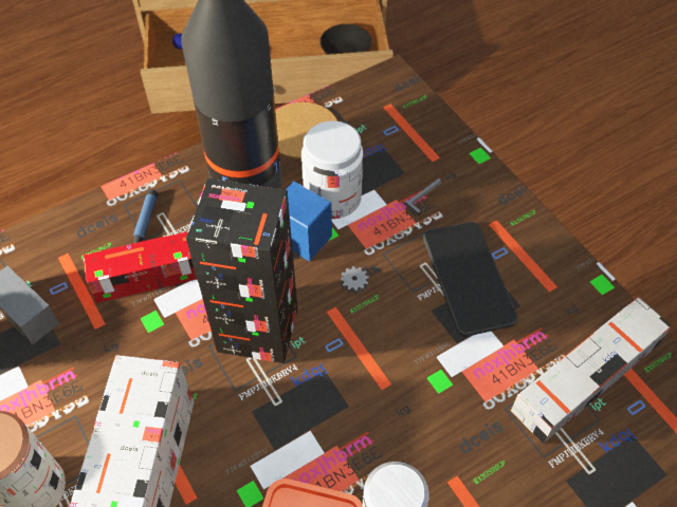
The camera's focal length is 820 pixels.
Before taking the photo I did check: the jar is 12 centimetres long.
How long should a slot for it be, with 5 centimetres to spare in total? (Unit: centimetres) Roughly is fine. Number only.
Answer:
17
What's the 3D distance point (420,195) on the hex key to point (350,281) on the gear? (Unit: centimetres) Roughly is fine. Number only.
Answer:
16
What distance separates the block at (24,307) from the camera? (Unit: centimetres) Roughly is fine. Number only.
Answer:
90
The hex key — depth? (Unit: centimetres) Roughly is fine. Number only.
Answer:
104
